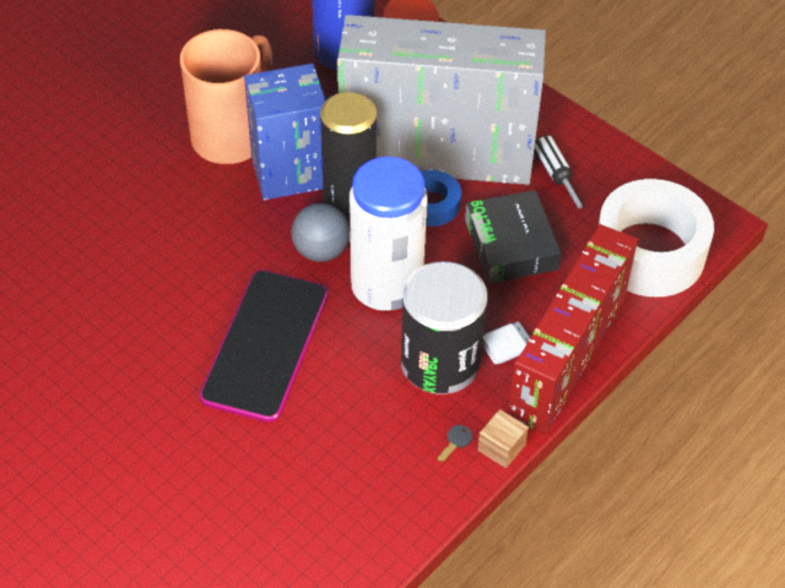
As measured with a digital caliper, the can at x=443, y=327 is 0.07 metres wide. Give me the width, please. 0.07 metres
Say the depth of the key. about 1.35 metres
